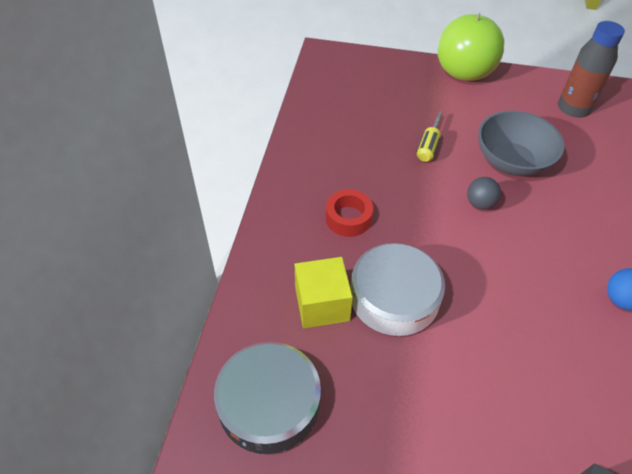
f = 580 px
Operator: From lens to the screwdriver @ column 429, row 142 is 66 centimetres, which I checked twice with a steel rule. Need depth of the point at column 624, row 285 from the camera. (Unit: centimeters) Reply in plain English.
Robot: The camera is separated from the point at column 624, row 285 by 52.8 centimetres.
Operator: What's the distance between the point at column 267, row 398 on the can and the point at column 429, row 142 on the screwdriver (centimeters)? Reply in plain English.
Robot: The straight-line distance between the point at column 267, row 398 on the can and the point at column 429, row 142 on the screwdriver is 35.2 centimetres.
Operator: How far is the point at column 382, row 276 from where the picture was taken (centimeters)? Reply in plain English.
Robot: The distance from the camera to the point at column 382, row 276 is 53 centimetres.
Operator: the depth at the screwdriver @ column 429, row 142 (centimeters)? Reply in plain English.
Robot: The scene depth at the screwdriver @ column 429, row 142 is 66 centimetres.
